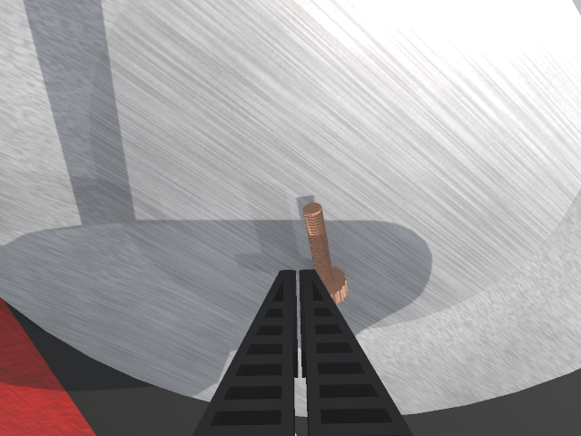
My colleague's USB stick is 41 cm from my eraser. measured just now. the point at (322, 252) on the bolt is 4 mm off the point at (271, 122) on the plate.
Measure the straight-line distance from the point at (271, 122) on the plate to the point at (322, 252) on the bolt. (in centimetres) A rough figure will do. 4 mm can't be right. It looks like about 4 cm.
